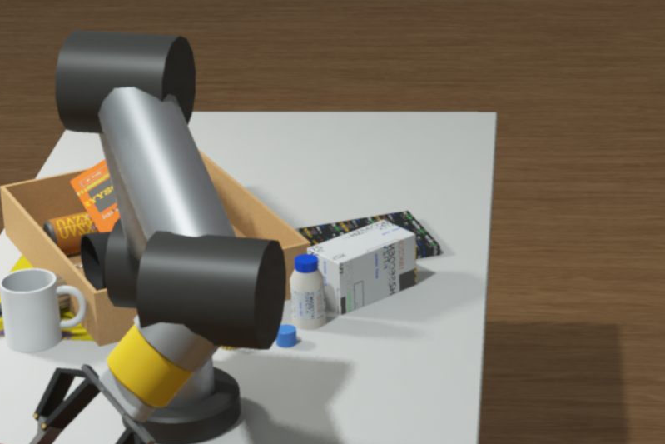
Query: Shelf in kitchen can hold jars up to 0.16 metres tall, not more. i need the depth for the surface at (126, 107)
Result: 1.91 metres
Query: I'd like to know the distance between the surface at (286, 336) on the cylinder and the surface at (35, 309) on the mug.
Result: 0.32 metres
